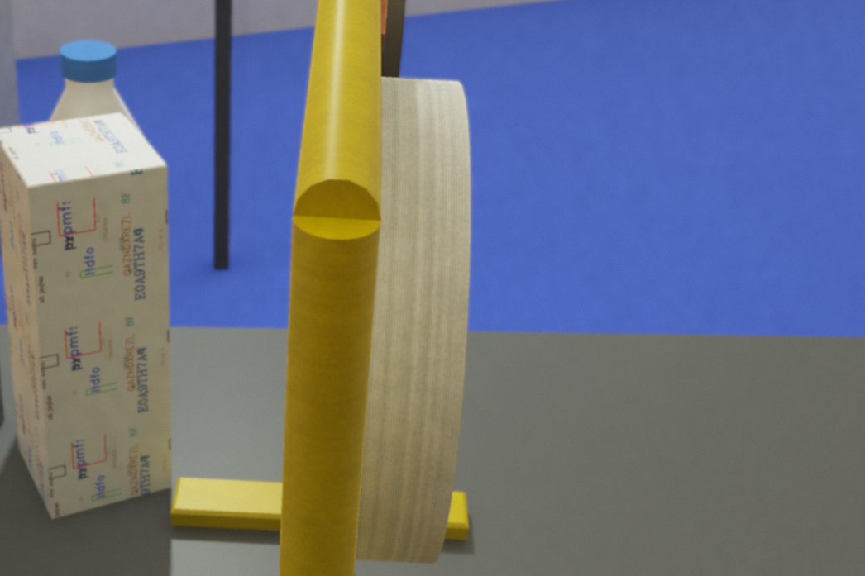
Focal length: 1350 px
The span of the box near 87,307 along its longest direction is 21 centimeters.
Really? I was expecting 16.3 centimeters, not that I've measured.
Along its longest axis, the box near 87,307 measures 21 centimeters.
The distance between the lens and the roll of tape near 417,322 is 24.1 centimeters.
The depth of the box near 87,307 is 67 centimeters.
